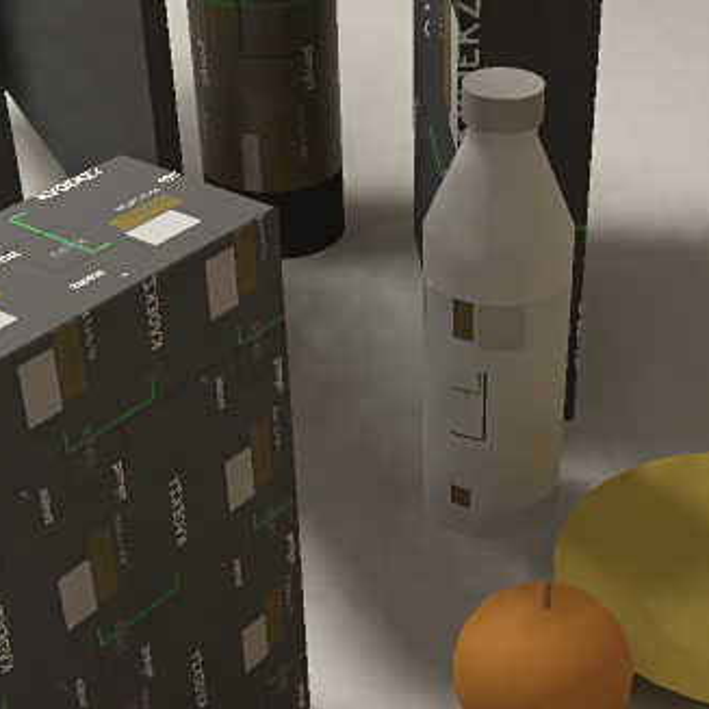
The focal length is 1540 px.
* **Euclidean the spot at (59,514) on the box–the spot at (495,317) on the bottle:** 9 inches
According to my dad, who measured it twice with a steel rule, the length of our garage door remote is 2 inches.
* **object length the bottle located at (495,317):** 7 inches
